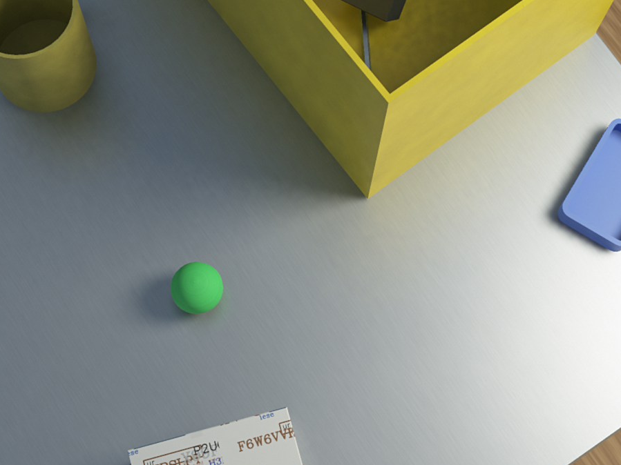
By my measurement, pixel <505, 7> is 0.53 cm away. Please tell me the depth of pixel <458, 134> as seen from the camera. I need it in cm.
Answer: about 111 cm
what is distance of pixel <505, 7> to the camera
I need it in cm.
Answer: That 0.53 cm doesn't fit this picture. I'd estimate 114.2 cm.
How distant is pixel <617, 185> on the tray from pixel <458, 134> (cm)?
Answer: about 14.5 cm
